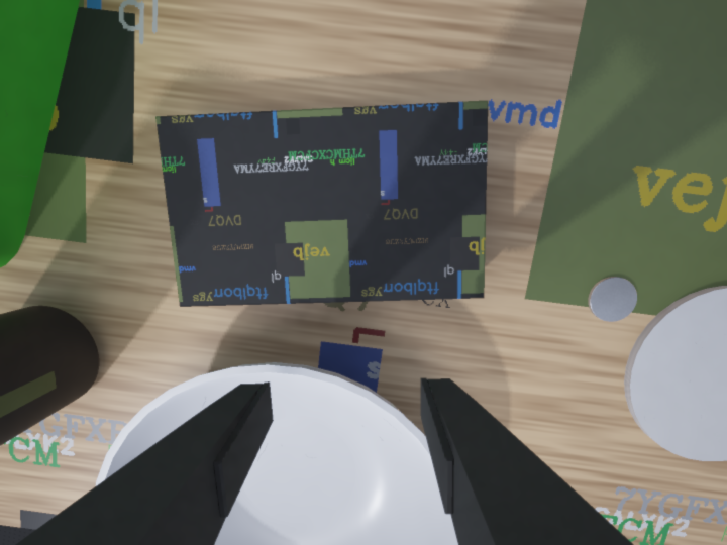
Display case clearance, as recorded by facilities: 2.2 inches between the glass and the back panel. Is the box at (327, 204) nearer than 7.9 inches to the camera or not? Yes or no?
Yes
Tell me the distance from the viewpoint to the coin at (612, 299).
That's 6.3 inches.
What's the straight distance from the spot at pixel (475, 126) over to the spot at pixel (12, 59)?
I get 7.3 inches.
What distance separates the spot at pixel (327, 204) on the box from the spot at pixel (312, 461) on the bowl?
Roughly 5.3 inches in a straight line.
